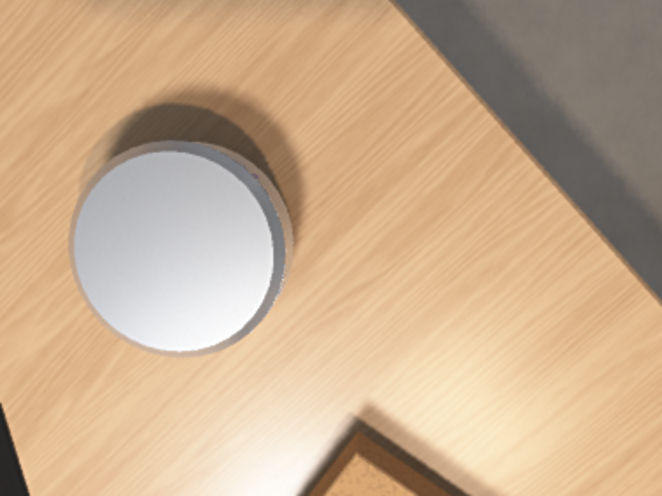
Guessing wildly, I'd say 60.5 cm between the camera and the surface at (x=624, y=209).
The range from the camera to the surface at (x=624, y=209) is 103.2 cm.
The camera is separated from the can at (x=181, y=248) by 26.8 cm.
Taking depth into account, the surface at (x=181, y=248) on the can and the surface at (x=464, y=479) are 16.3 cm apart.
